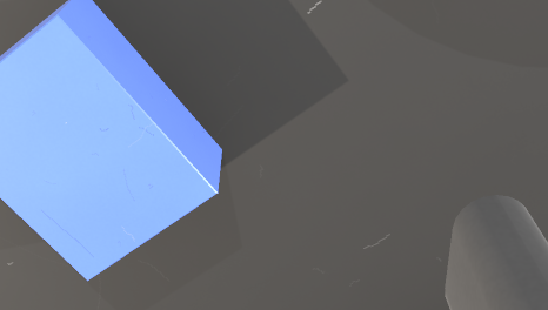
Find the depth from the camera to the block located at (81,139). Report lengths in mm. 191 millimeters.
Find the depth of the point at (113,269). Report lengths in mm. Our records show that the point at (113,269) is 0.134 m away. 134 millimeters.
